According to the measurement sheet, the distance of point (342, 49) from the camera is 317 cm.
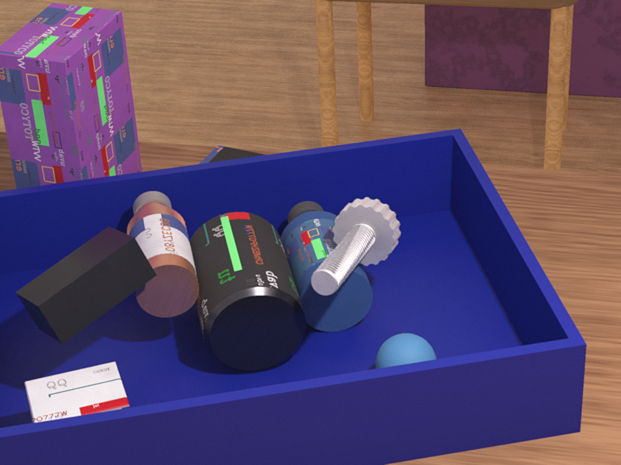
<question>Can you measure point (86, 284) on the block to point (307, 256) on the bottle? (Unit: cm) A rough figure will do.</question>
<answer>around 18 cm</answer>
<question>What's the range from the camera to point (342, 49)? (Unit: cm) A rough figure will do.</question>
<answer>317 cm</answer>
